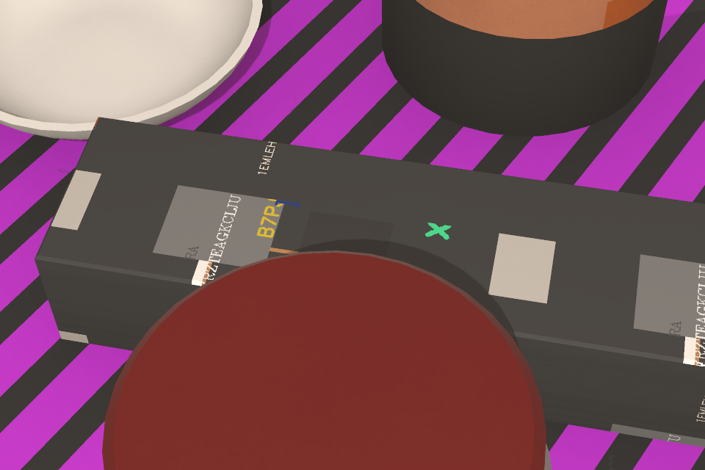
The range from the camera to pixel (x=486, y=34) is 37.2 cm.
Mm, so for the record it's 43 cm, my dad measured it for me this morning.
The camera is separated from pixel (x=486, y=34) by 43 cm.
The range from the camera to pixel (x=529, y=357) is 36.7 cm.
